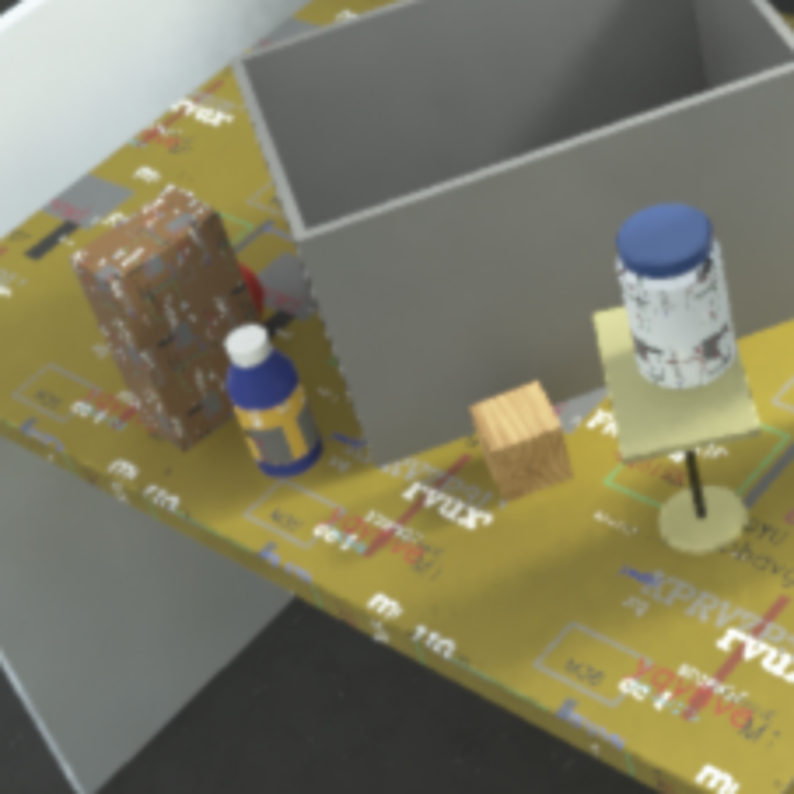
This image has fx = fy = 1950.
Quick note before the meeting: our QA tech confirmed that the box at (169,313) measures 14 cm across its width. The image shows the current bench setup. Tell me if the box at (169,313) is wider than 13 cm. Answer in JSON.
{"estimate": true}

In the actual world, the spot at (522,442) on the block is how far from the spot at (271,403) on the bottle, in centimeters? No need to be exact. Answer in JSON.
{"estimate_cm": 24}

